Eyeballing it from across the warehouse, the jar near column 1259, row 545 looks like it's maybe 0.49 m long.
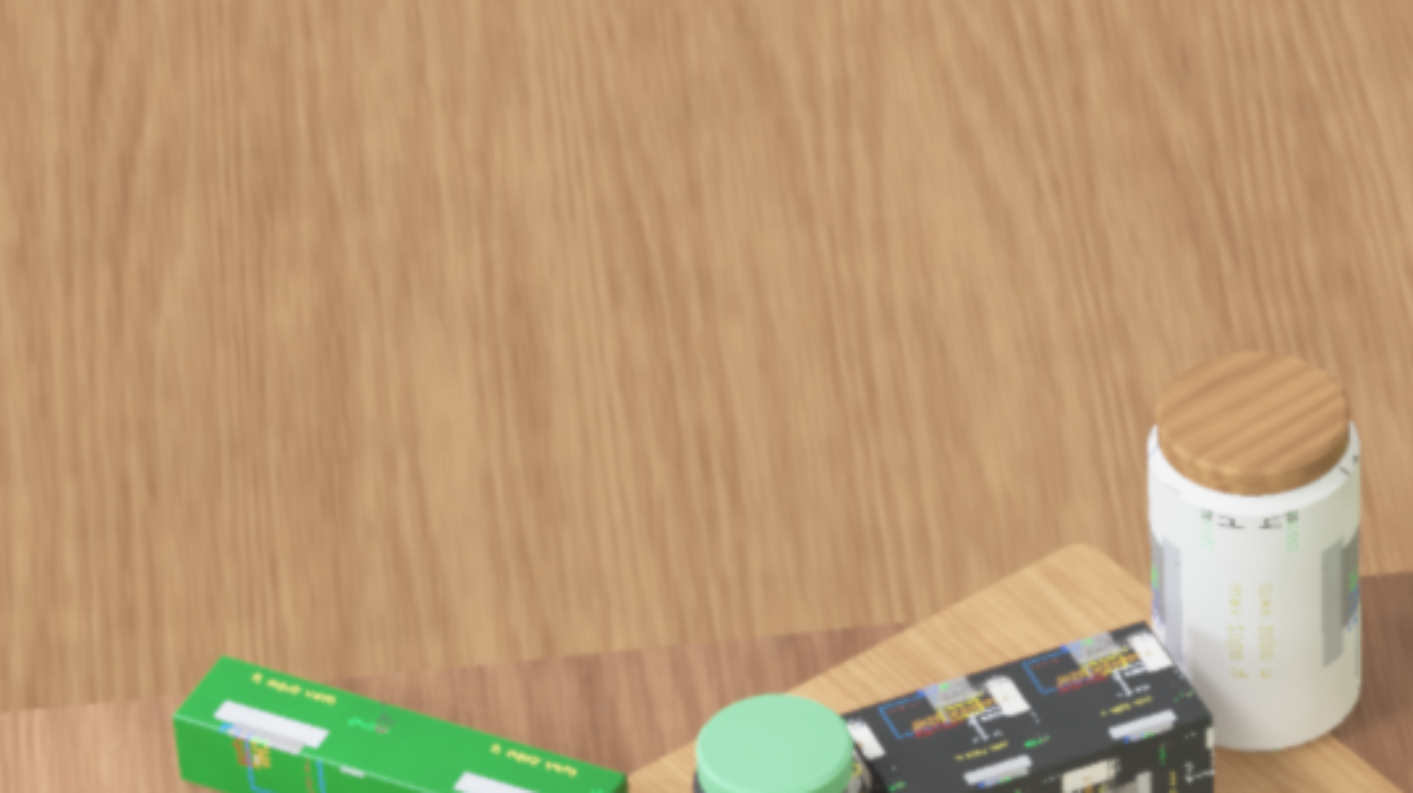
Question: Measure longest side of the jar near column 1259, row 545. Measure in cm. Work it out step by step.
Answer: Depth ~ 341.8 cm
Endpoints: (1254, 352), (1254, 749)
Size in pixels = 749 - 352 = 397 px
Focal length ~ 8300 px
Physical size = depth * size in pixels / focal length = 341.8 * 397 / 8300 = 16.3 cm
